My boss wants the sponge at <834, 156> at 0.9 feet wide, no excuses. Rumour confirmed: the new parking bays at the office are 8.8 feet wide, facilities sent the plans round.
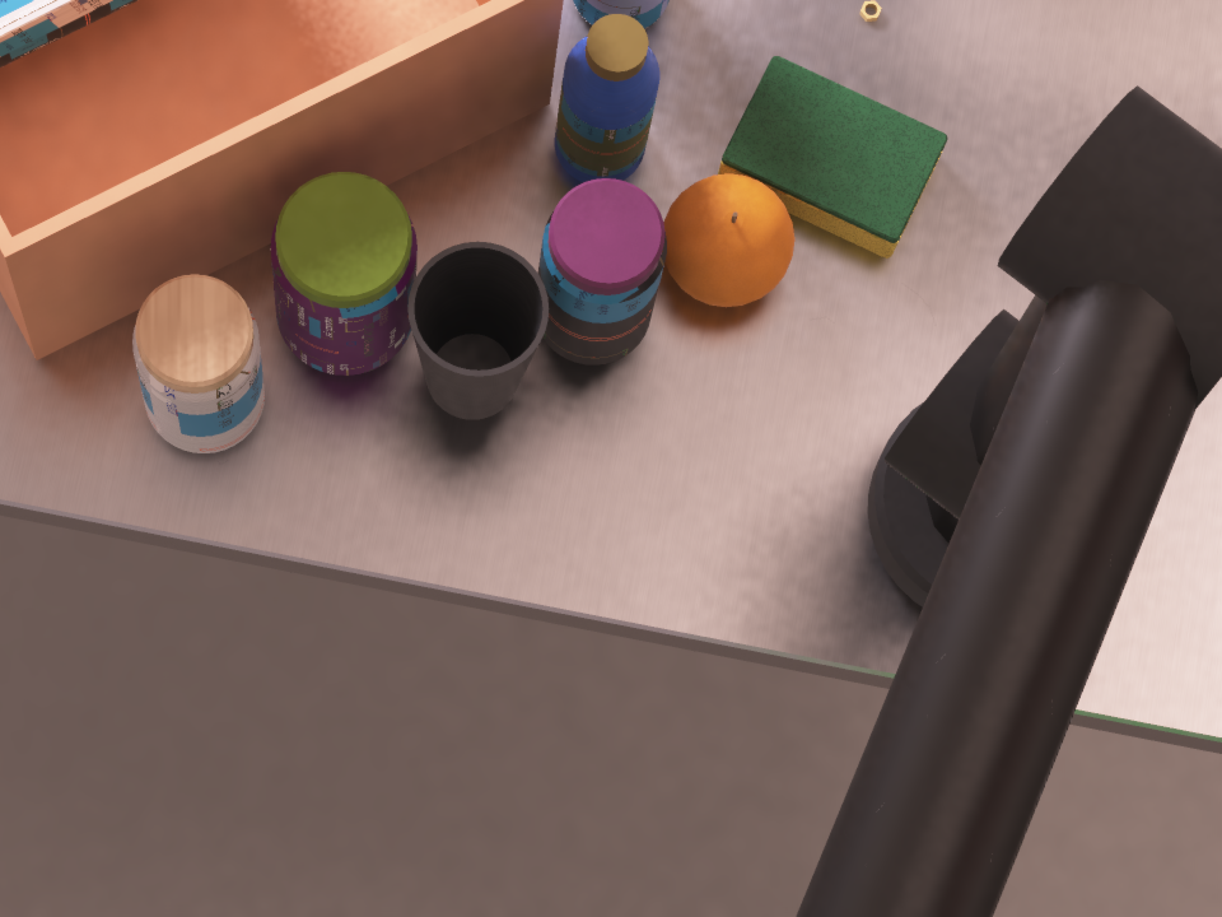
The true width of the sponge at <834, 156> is 0.3 feet.
